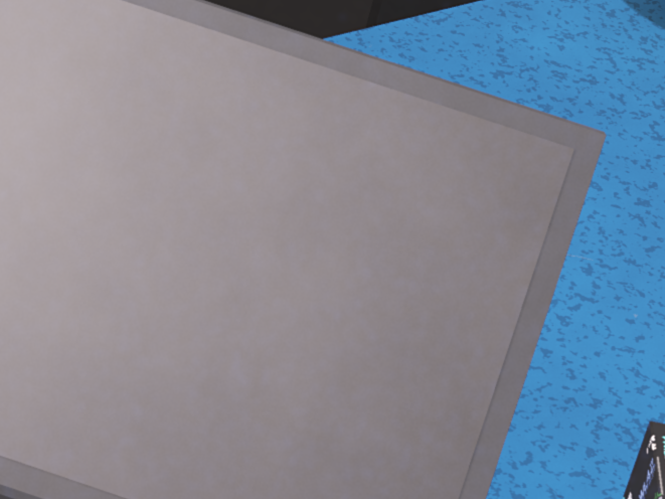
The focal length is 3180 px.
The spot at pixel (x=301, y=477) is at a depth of 1114 millimetres.
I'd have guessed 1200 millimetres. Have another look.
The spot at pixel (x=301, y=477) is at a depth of 1114 millimetres.
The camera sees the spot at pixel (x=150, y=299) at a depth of 1118 millimetres.
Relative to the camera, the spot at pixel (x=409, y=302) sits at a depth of 1110 millimetres.
